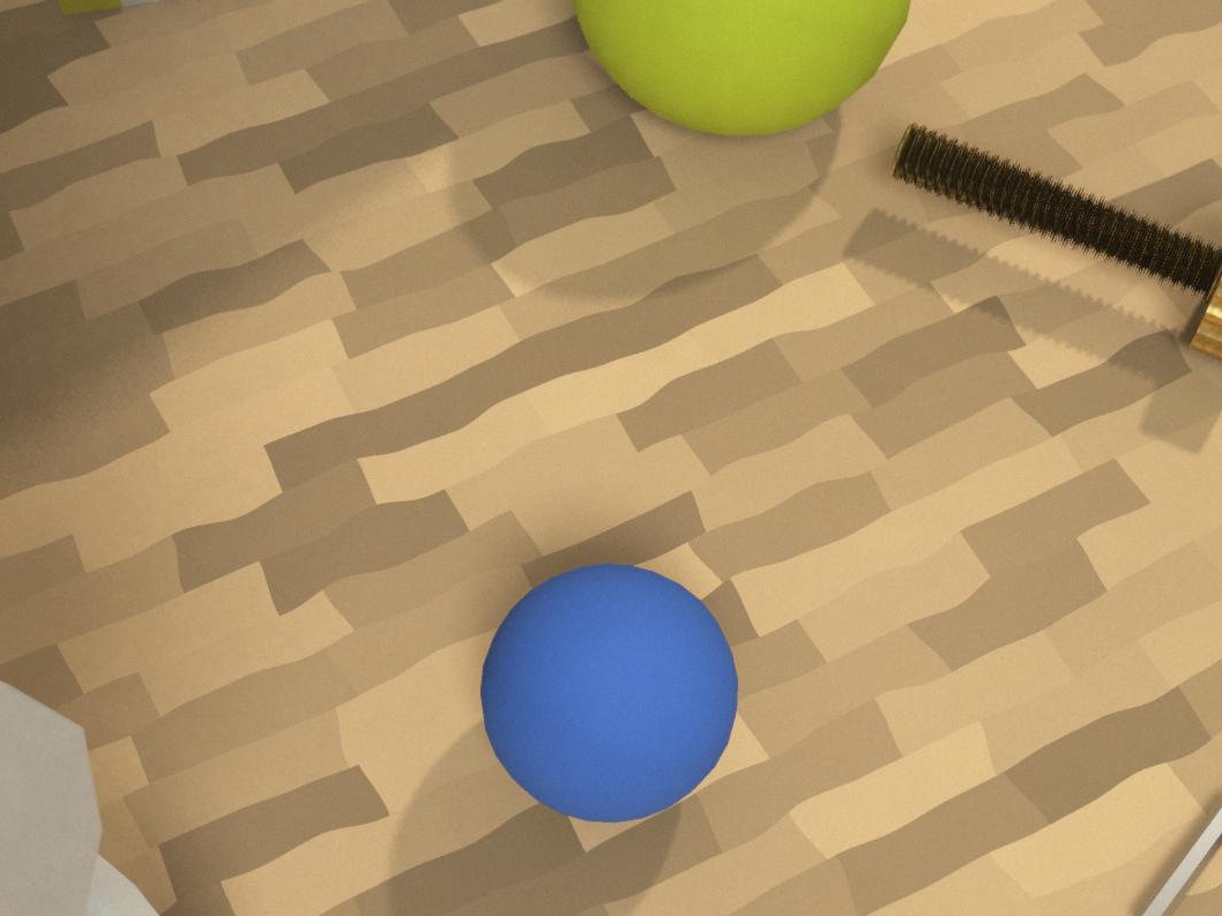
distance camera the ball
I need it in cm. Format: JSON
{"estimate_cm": 26.2}
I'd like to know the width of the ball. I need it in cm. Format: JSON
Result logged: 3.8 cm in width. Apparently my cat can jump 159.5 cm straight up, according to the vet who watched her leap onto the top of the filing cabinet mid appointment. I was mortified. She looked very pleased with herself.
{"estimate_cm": 3.8}
